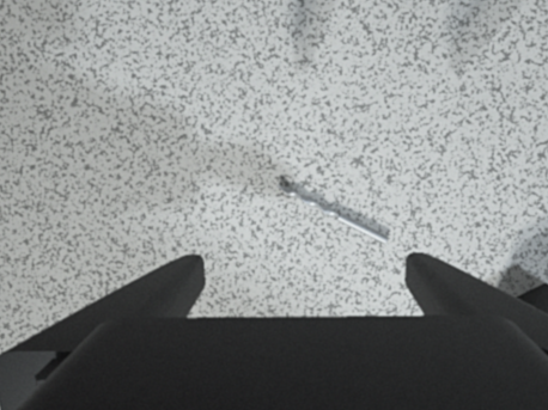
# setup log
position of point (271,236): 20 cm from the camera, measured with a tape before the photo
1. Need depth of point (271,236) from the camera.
20 cm
